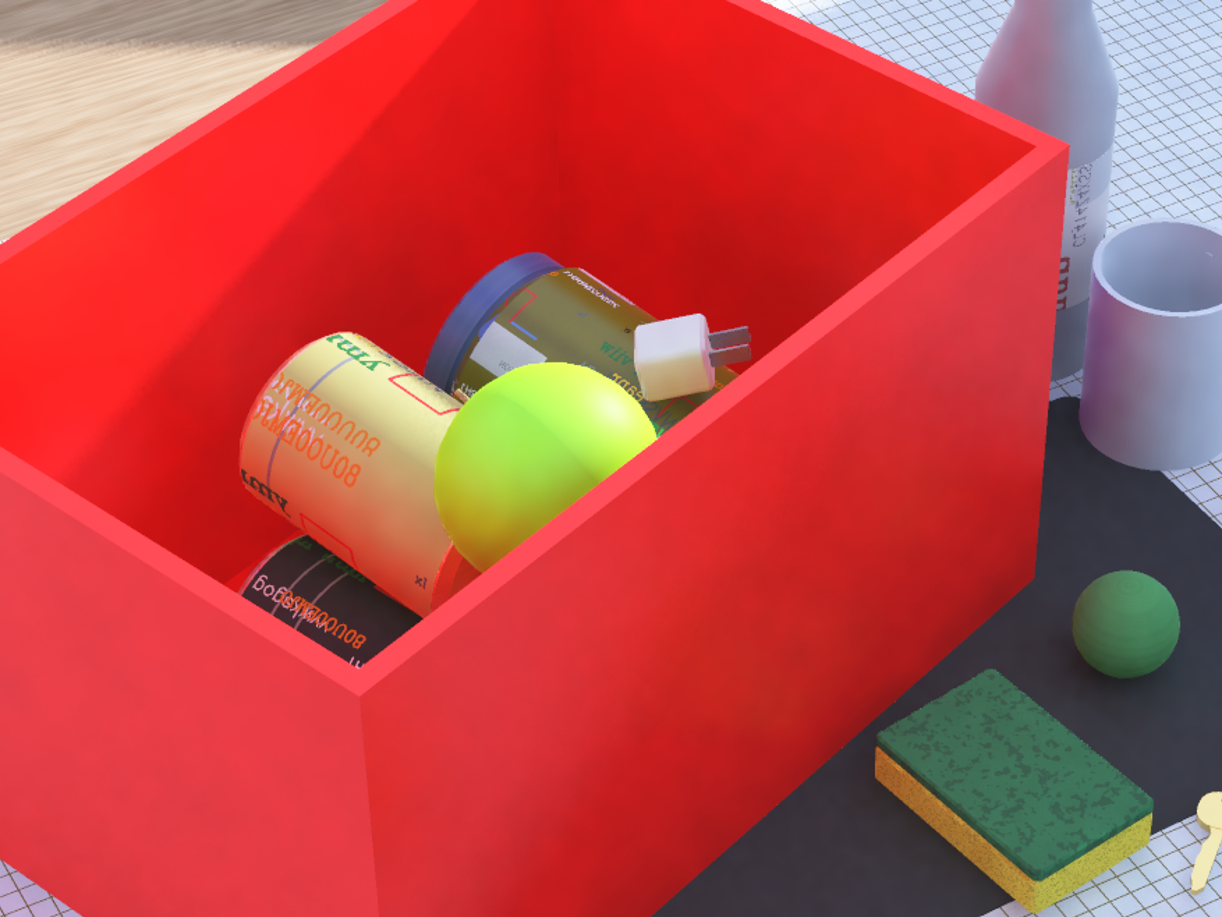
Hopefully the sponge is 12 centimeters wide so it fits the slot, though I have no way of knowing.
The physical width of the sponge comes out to 7 centimeters.
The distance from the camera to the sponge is 139 centimeters.
